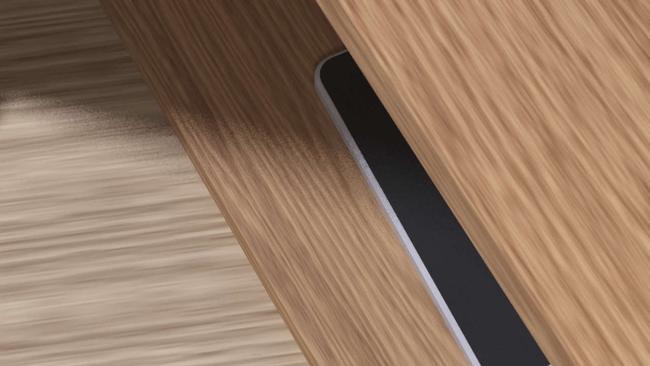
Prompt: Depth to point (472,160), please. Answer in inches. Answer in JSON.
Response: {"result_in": 16}

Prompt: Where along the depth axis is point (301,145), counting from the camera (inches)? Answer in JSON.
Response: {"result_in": 27.1}

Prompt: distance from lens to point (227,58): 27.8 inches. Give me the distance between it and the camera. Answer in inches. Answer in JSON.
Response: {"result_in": 27.8}

